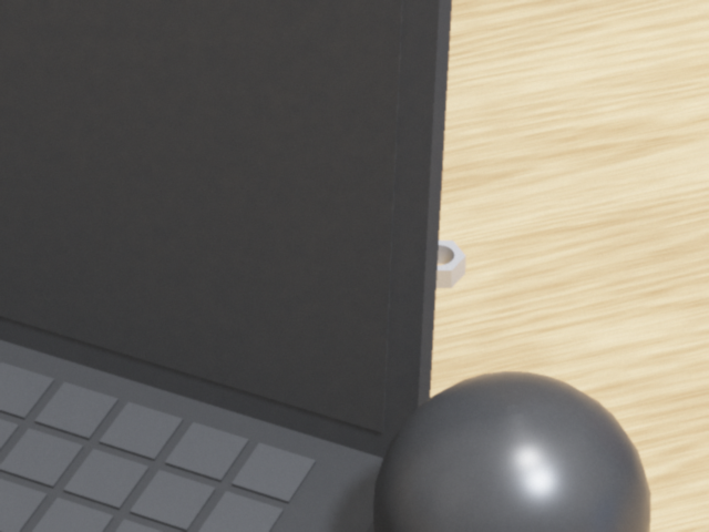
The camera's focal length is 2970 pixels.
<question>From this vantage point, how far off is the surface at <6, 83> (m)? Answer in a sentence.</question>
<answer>It's about 0.744 metres away.</answer>
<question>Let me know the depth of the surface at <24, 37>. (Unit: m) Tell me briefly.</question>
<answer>0.734 metres, roughly.</answer>
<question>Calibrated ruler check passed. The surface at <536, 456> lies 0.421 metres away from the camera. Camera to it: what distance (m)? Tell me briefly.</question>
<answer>From what you told me, 0.421 metres.</answer>
